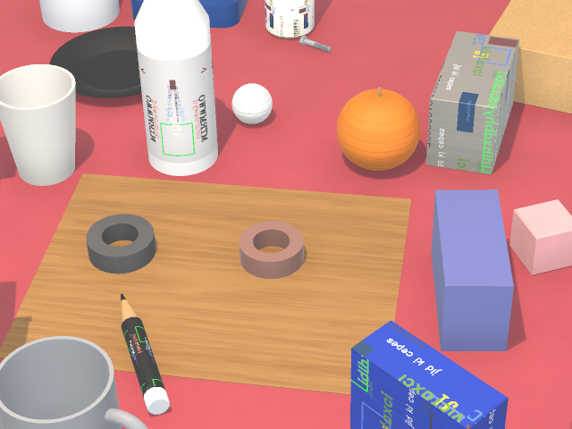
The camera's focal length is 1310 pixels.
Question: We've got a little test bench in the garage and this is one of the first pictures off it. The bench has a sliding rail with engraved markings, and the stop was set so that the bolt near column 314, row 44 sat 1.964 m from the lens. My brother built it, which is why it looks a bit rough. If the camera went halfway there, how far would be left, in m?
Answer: 0.982 m

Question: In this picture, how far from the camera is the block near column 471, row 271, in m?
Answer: 1.416 m

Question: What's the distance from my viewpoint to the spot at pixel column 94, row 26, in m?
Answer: 2.027 m

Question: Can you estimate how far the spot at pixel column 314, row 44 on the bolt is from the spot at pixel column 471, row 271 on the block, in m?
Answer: 0.652 m

